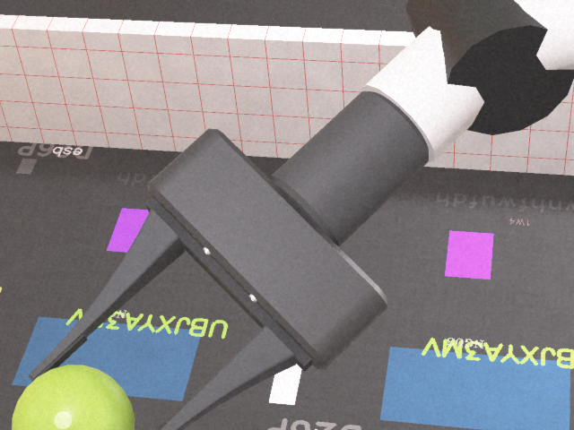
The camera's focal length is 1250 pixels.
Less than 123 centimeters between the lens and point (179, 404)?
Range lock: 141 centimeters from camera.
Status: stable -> No
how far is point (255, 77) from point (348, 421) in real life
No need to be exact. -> 47 centimeters
